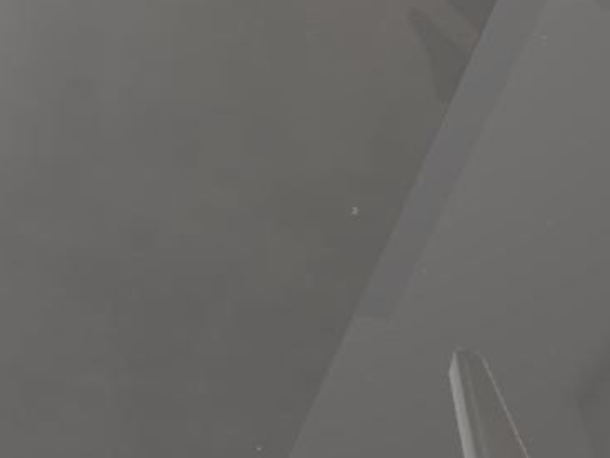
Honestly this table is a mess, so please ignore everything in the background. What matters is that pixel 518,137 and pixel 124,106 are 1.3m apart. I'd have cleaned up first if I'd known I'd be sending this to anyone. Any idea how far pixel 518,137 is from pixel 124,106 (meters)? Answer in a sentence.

It comes to 1.3m.

